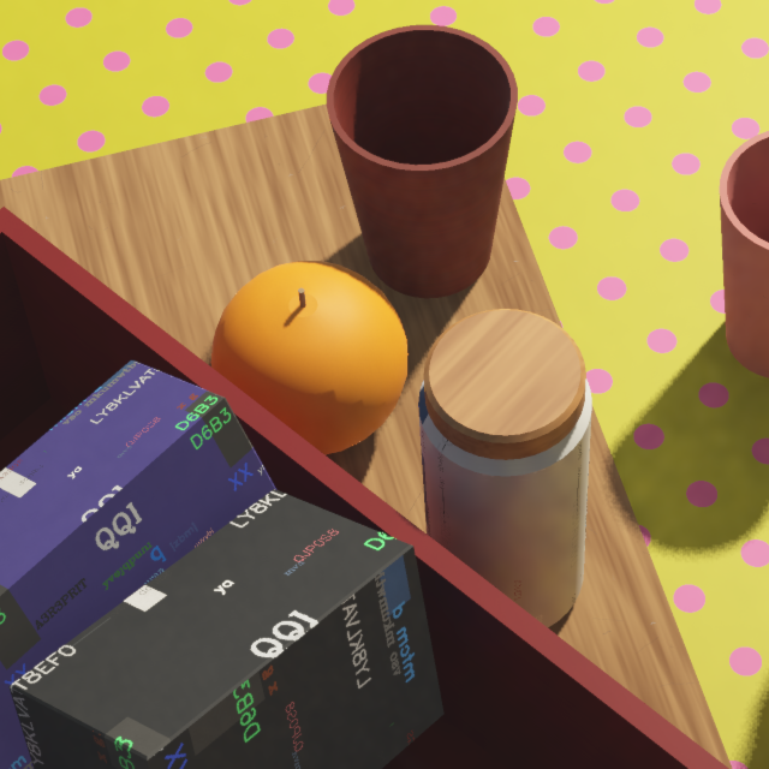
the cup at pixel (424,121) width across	7.2 centimetres
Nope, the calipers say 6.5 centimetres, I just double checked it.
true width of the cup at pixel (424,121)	6.5 centimetres
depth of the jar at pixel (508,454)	75.5 centimetres
